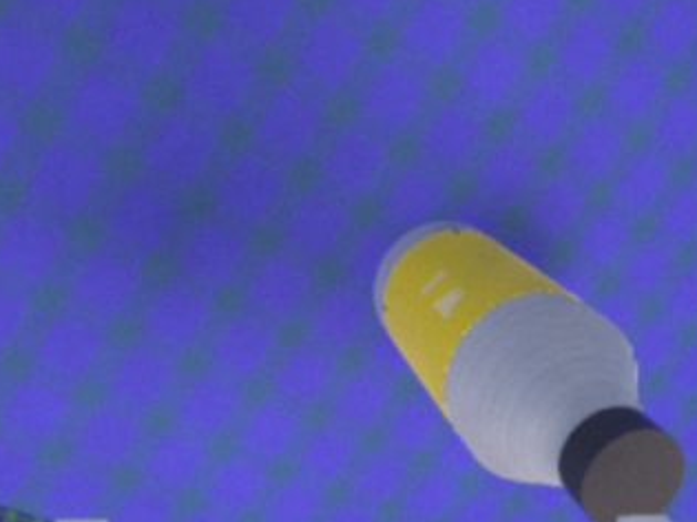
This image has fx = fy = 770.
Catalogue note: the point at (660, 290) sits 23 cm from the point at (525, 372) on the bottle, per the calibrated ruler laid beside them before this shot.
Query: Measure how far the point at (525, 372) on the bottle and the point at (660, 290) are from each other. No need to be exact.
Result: 23 cm
